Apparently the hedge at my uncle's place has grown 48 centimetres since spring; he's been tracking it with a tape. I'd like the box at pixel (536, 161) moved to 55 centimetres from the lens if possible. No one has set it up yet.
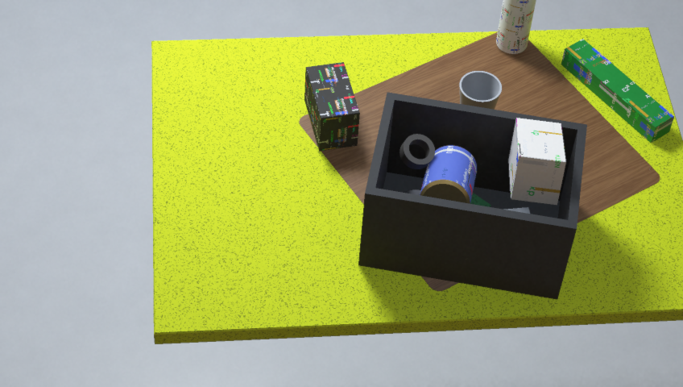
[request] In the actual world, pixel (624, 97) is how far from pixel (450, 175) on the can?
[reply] 43 centimetres
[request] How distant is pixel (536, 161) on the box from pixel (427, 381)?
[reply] 105 centimetres
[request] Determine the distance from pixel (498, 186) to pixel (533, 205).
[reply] 6 centimetres
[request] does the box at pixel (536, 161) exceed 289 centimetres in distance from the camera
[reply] no
